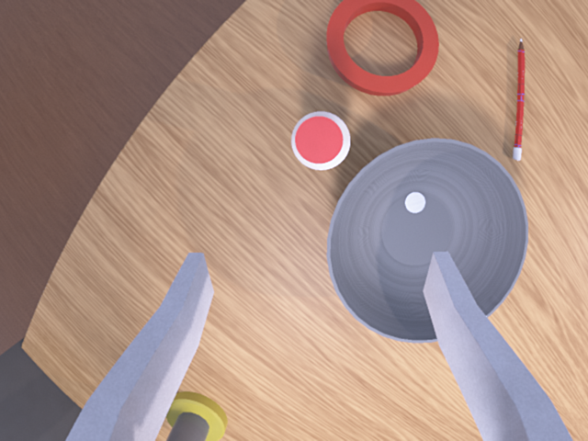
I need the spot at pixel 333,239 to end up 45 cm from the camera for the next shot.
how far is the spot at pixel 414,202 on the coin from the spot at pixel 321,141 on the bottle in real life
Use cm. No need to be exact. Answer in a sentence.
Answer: The Euclidean distance from the spot at pixel 321,141 on the bottle to the spot at pixel 414,202 on the coin measures 16 cm.
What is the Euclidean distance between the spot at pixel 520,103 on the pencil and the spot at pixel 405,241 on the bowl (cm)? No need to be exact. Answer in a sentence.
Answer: The distance from the spot at pixel 520,103 on the pencil to the spot at pixel 405,241 on the bowl is 19 cm.
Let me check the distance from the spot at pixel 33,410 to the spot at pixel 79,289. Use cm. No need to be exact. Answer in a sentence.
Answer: The straight-line distance between the spot at pixel 33,410 and the spot at pixel 79,289 is 25 cm.
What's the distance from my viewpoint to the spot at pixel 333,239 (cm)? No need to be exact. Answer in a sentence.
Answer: The spot at pixel 333,239 sits 29 cm from the camera.
